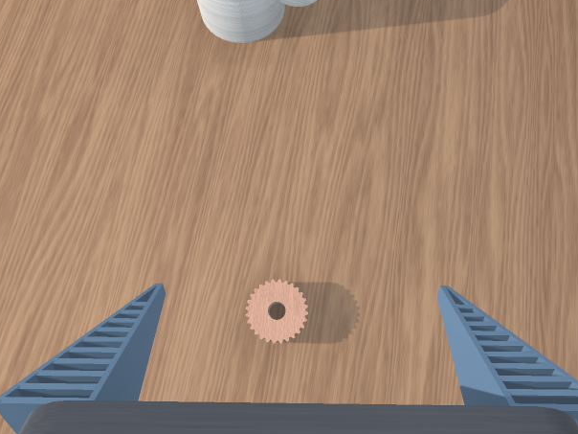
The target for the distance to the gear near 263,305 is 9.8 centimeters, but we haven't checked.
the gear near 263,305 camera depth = 26.9 centimeters
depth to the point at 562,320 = 28.3 centimeters
